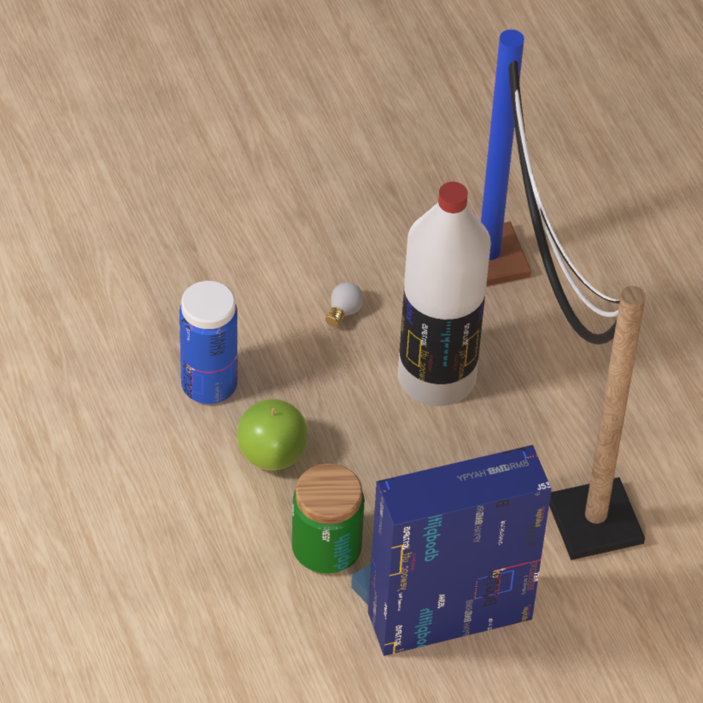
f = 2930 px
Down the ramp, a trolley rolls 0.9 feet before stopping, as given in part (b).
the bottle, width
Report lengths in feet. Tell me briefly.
In reality, the bottle is 0.3 feet wide.
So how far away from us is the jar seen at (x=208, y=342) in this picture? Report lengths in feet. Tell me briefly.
The distance between the lens and the jar seen at (x=208, y=342) is 10.3 feet.
